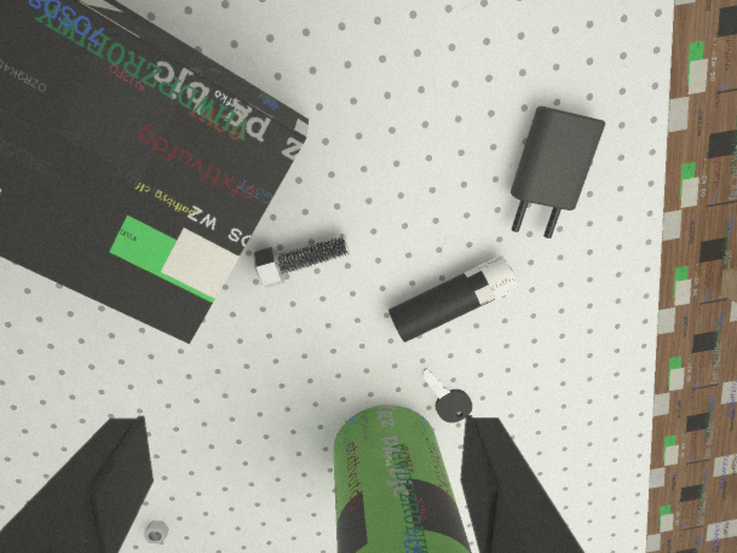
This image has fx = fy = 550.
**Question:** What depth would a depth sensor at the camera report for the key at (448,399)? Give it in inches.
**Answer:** 13.6 inches.

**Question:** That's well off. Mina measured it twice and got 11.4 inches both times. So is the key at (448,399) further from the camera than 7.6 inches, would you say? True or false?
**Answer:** True.

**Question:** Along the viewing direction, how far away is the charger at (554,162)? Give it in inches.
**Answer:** 9.2 inches.

